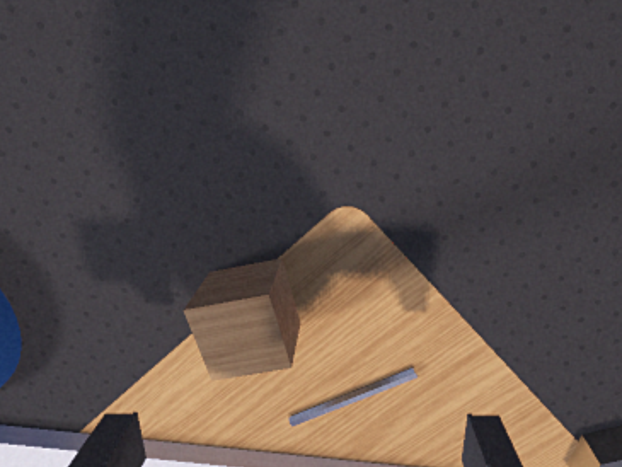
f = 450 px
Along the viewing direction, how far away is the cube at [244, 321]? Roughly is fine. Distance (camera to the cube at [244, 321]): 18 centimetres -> 18 centimetres
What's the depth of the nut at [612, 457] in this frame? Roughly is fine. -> 21 centimetres
